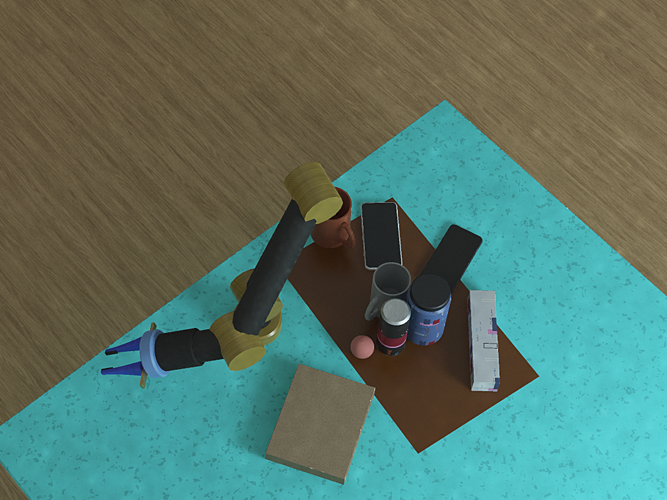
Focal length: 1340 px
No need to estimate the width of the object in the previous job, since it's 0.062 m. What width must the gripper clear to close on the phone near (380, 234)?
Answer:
Width-wise, the phone near (380, 234) comes in at 0.07 m.
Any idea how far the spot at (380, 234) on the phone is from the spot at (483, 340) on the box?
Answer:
The spot at (380, 234) on the phone and the spot at (483, 340) on the box are 0.3 m apart.
